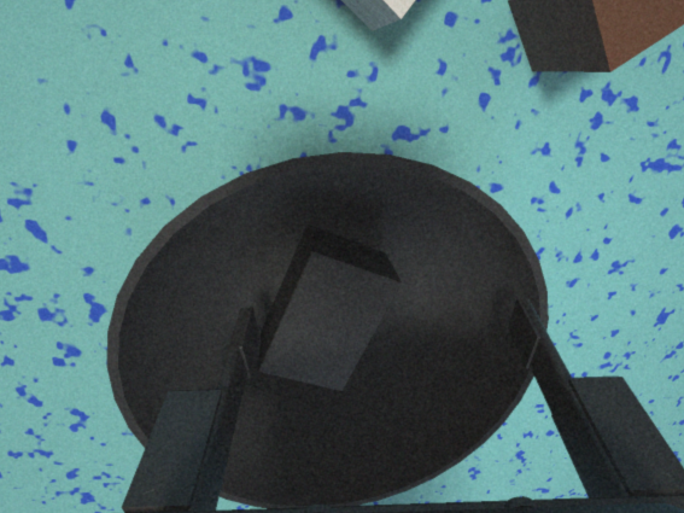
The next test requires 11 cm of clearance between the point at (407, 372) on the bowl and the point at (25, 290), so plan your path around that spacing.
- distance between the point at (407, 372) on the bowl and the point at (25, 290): 15.2 cm
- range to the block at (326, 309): 13 cm
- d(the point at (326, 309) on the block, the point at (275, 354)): 2.4 cm
